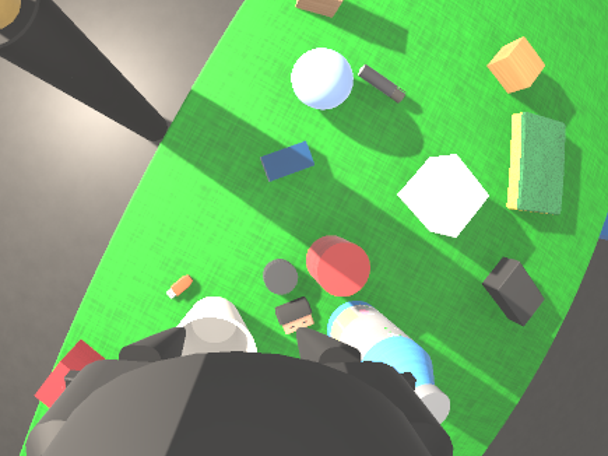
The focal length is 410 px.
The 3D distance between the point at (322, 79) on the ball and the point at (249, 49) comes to 9.1 cm.
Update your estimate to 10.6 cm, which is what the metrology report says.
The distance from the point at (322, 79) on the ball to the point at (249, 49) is 10.6 cm.
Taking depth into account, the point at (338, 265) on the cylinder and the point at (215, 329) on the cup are 16 cm apart.
